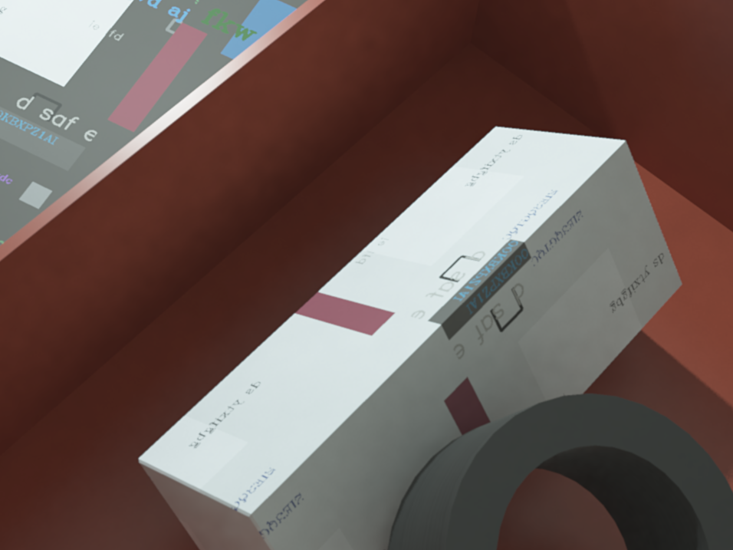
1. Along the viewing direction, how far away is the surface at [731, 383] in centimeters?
58.2
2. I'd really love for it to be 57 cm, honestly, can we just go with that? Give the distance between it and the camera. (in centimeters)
58.2
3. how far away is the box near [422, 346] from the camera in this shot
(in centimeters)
47.3
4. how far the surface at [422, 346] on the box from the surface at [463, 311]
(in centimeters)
2
